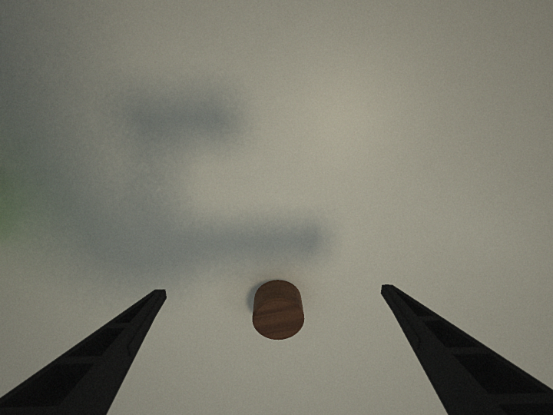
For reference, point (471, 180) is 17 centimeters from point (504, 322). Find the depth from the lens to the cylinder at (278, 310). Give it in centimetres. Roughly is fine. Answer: around 22 centimeters
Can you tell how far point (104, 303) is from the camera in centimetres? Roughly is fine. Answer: around 25 centimeters
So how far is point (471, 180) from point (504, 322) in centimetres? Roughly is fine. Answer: 17 centimeters
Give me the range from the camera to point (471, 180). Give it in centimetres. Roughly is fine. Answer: around 22 centimeters
